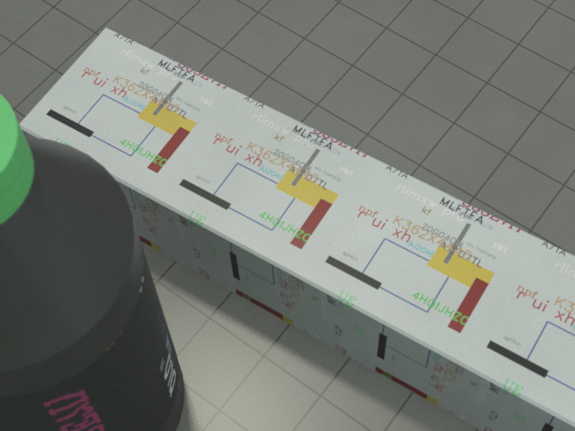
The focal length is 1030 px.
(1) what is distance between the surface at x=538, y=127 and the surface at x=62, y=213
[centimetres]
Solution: 20.5
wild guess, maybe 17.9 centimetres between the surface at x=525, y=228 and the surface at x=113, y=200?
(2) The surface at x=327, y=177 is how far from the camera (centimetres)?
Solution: 31.4
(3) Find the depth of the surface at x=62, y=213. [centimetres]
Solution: 21.9
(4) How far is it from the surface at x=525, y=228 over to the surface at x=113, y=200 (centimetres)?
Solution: 16.3
